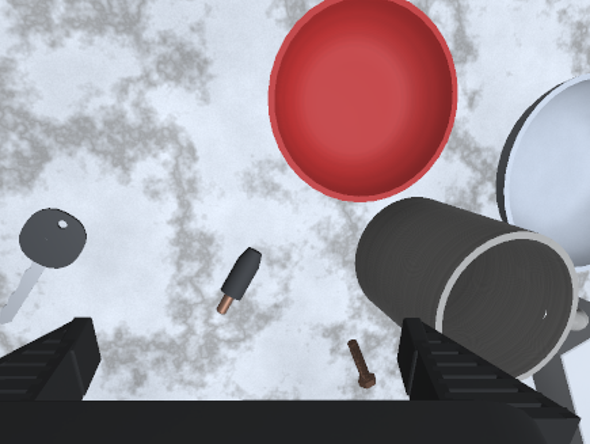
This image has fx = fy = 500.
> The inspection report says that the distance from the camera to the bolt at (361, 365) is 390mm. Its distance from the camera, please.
390mm.
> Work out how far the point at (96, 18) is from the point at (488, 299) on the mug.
320mm.
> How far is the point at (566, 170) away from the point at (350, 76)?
203mm.
